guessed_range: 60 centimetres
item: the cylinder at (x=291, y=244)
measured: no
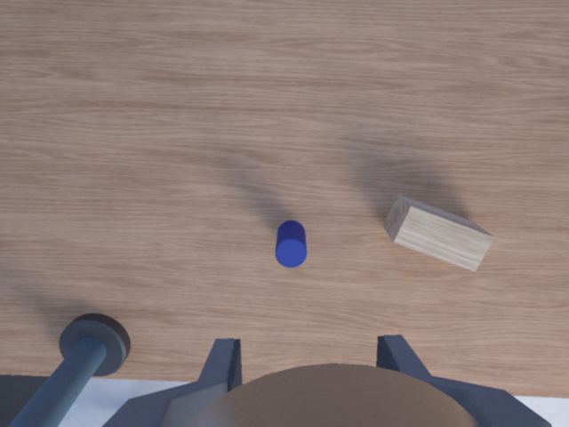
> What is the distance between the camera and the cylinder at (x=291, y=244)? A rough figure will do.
~41 centimetres.
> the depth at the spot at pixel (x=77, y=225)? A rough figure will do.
~48 centimetres.
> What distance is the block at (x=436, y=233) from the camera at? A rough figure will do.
~42 centimetres.
